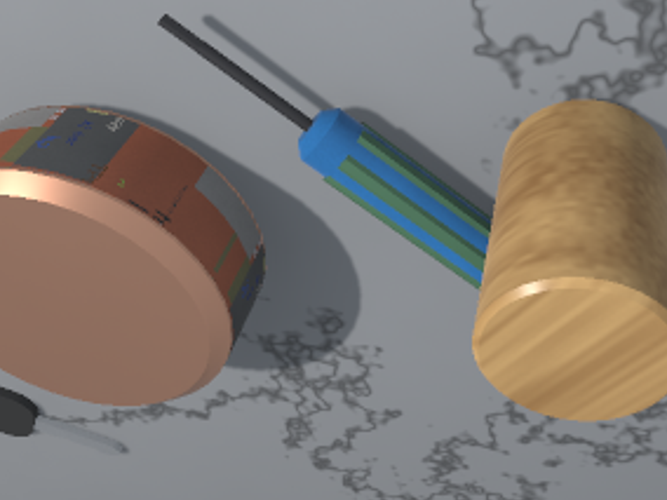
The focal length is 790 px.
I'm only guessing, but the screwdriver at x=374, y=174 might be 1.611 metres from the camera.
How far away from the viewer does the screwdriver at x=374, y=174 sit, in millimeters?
186
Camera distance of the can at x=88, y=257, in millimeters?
200
